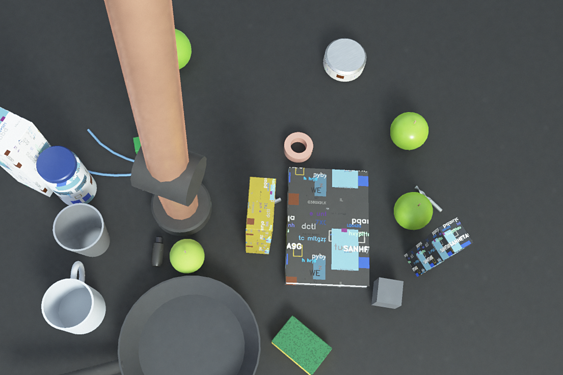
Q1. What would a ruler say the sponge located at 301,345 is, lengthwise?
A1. 9cm

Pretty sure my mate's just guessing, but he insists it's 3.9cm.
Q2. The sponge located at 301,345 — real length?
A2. 9cm

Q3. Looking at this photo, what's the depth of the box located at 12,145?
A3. 87.7cm

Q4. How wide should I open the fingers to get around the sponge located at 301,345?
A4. 5.9cm

